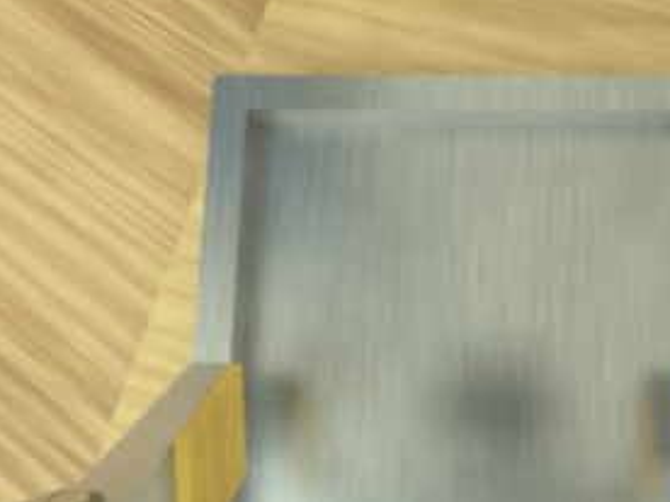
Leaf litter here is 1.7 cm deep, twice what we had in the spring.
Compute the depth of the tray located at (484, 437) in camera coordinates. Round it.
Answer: 19 cm
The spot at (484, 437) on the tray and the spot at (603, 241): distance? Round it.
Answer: 5 cm
